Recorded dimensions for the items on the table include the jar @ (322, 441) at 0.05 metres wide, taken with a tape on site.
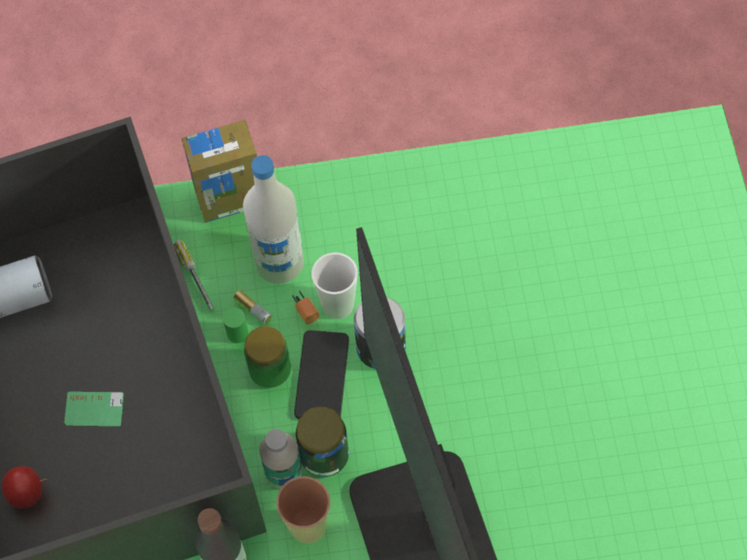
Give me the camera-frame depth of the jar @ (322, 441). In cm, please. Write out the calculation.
Real size = 5.0 cm (as stated)
Edge pixels: (297, 444), (347, 438)
Apparent size = sqrt((347 - 297)^2 + (444 - 438)^2) = 50 px
Focal length ≈ 1620 px
Depth = focal length * real size / apparent size = 1620 * 5.0 / 50 = 162.0 cm
